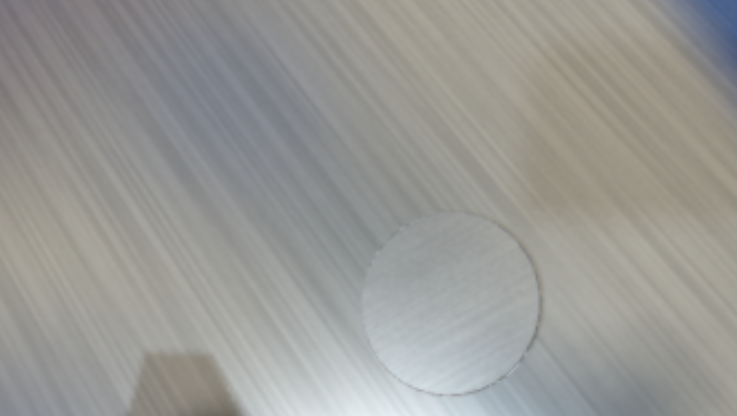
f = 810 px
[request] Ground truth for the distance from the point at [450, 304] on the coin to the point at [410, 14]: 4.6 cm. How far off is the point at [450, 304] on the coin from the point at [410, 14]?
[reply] 4.6 cm
